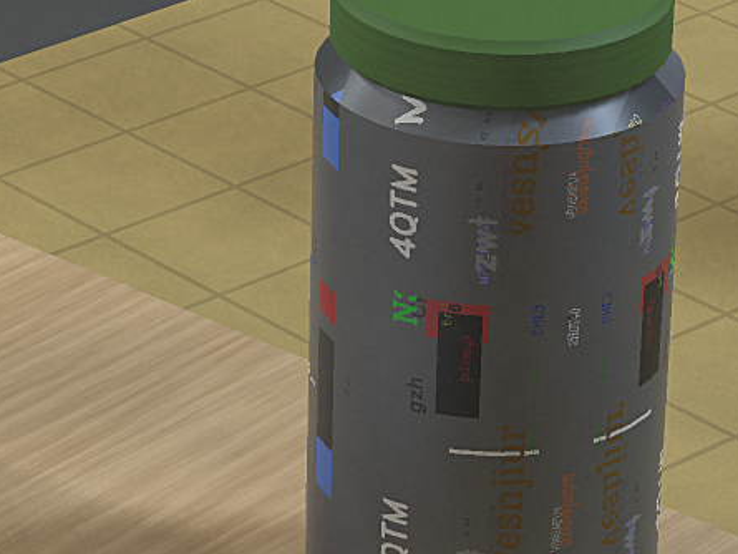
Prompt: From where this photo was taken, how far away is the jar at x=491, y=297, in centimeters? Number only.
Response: 87.2

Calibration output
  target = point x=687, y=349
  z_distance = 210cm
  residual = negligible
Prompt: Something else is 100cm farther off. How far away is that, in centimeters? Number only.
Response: 310

